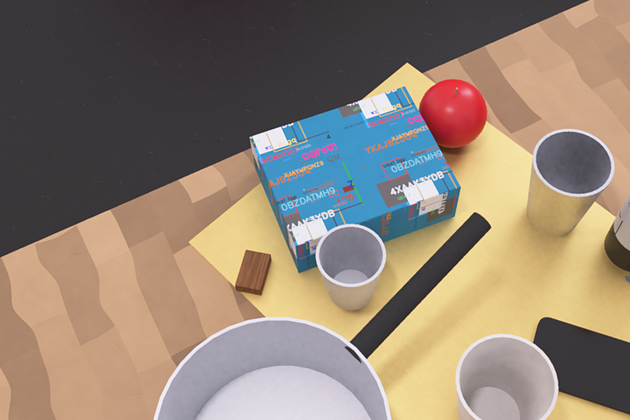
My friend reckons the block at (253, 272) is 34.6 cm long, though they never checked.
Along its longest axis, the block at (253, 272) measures 4.6 cm.
